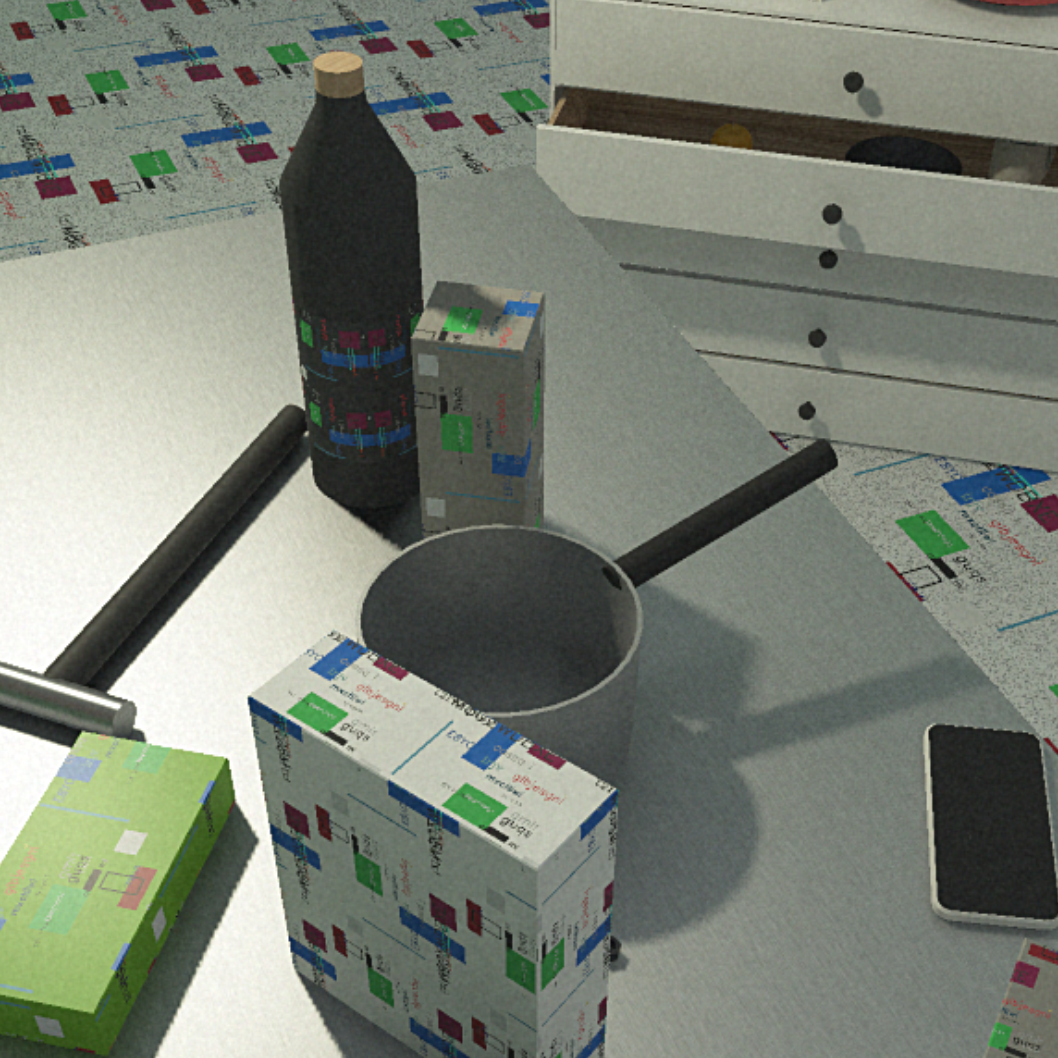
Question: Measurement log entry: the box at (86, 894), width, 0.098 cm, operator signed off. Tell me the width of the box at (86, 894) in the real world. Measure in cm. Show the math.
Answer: 0.098 cm can't be right, so I'll go by the picture.
Distance from the camera ≈ 89.7 cm
Endpoints: (10, 851), (168, 931)
Apparent size = √((168 − 10)² + (931 − 851)²) = 177 px
Focal length ≈ 1640 px
True size = distance from the camera × apparent size / focal length = 89.7 × 177 / 1640 = 9.7 cm
